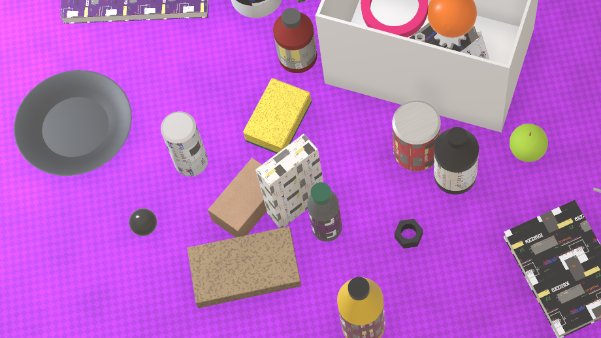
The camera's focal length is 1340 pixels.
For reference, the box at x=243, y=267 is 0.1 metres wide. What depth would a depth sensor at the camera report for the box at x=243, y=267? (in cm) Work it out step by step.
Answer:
Physical size = 10.0 cm (your figure)
Opposite edges: (237, 237), (249, 297)
Size in pixels = sqrt((249 - 237)^2 + (297 - 237)^2) = 61 px
Depth = focal length * physical size / size in pixels = 1340 * 10.0 / 61 = 219.7 cm
